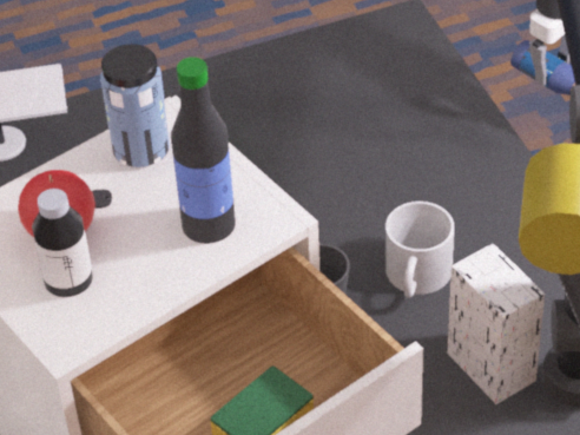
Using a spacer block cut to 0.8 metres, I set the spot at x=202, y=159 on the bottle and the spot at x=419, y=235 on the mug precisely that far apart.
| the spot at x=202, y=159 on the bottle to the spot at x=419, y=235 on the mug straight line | 0.8 metres |
